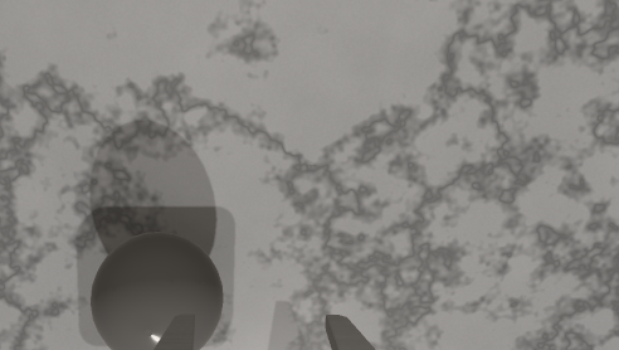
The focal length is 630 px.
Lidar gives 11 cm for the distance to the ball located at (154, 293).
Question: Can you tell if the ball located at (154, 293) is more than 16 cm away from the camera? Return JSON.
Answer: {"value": false}

